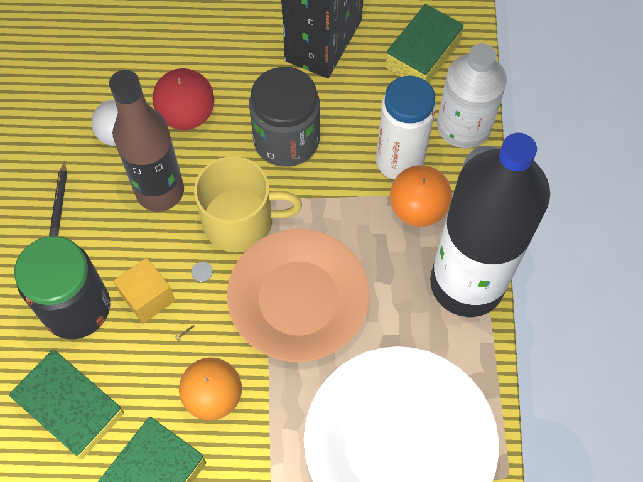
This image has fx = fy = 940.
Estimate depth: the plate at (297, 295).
Approximately 1086 mm

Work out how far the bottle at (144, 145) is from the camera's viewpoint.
Approximately 1003 mm

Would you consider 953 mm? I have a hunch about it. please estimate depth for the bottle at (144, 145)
Approximately 1003 mm

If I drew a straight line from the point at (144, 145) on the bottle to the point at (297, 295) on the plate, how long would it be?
Approximately 245 mm

